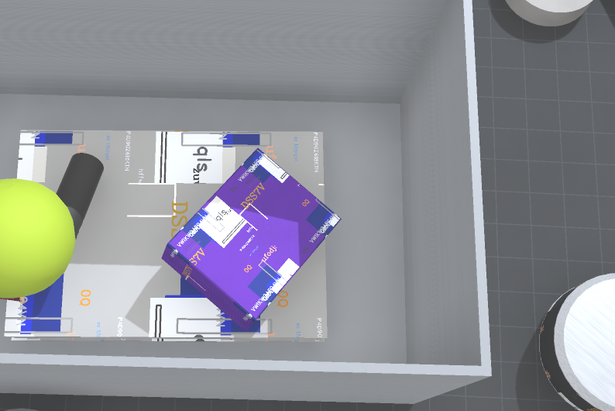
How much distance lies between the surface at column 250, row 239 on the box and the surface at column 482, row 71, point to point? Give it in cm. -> Roughly 21.4 centimetres.
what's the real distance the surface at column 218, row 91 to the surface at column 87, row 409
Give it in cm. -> Roughly 21.7 centimetres.
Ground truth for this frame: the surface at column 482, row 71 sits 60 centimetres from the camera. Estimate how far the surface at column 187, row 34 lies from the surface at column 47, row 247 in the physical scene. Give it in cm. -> Roughly 14.8 centimetres.
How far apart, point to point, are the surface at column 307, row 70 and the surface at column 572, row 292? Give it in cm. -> Roughly 20.8 centimetres.
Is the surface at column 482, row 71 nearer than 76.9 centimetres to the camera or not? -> Yes.
